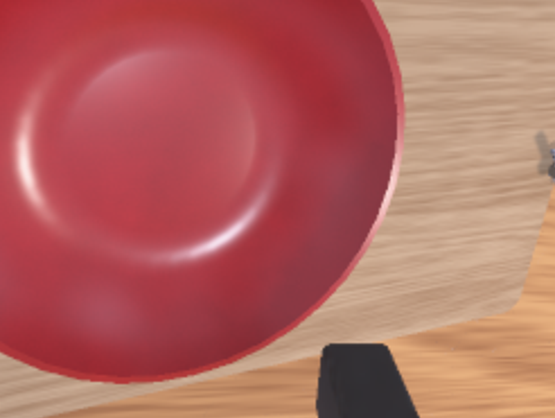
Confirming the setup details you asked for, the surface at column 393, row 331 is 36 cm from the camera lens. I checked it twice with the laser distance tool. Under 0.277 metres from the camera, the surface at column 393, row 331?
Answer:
No
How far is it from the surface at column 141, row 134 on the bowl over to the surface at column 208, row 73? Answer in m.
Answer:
0.042 metres
